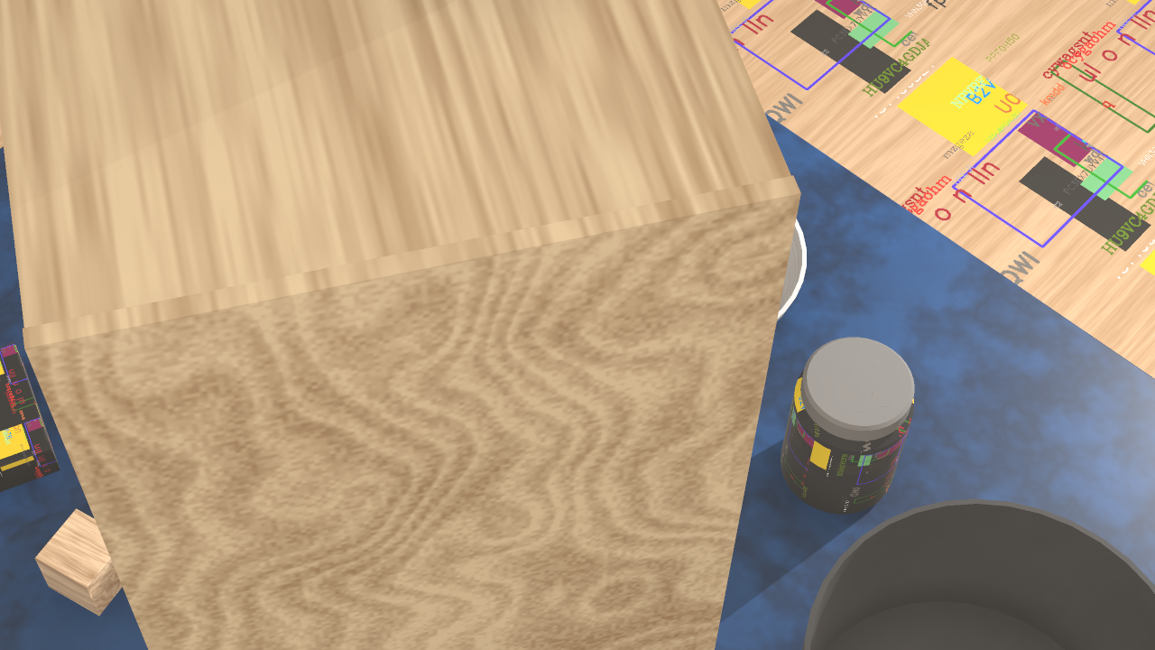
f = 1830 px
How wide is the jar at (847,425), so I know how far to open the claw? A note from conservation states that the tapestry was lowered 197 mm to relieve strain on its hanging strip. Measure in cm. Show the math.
Distance ≈ 104.8 cm
Endpoints: (790, 407), (903, 442)
Apparent size = √((903 − 790)² + (442 − 407)²) = 118 px
Actual size = distance × apparent size ÷ focal length = 104.8 × 118 ÷ 1830 = 6.8 cm
